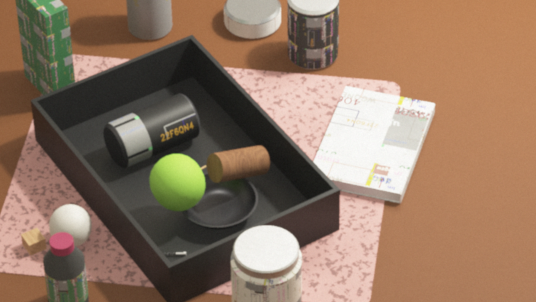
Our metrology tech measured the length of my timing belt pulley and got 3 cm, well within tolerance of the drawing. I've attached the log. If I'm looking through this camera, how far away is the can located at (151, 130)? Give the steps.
Real size: about 13.3 cm
Edge pixels: (107, 149), (196, 111)
Size in pixels = sqrt((196 - 107)^2 + (149 - 111)^2) = 97 px
Focal length: about 1970 px
Distance from the camera = focal length * real size / size in pixels = 1970 * 13.3 / 97 = 270.1 cm
